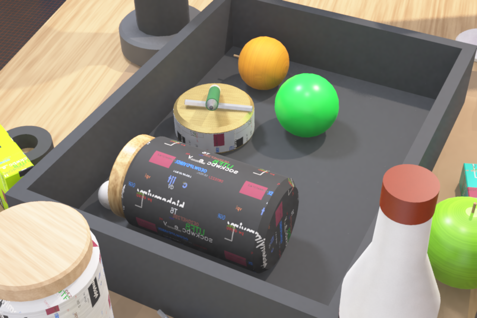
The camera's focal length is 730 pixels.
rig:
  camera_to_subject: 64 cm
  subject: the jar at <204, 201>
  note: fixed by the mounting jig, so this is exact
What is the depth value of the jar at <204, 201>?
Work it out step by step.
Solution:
Depth = 64.0 cm (given)
So the depth is 64.0 cm.
